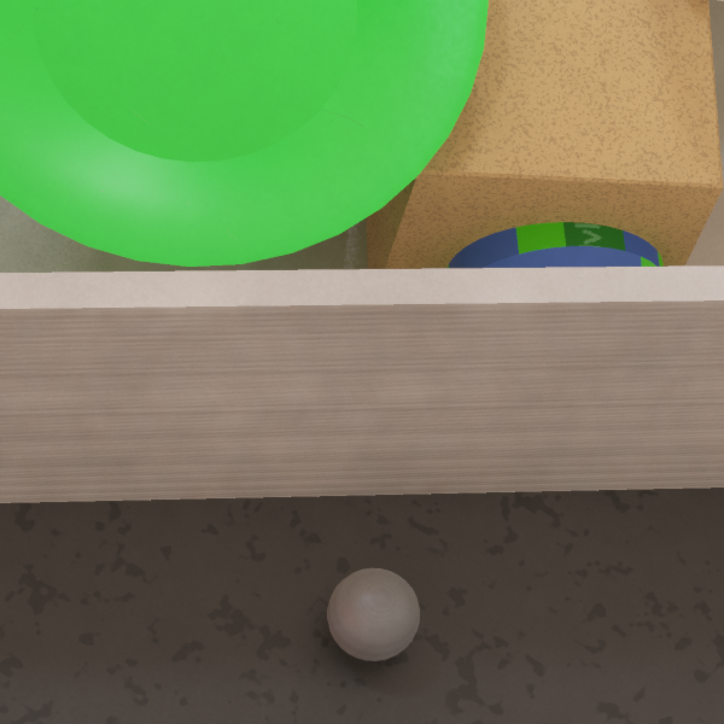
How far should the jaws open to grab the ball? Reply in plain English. Roughly 0.025 meters.
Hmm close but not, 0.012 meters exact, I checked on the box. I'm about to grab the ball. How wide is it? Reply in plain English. 0.012 meters, as you mentioned.
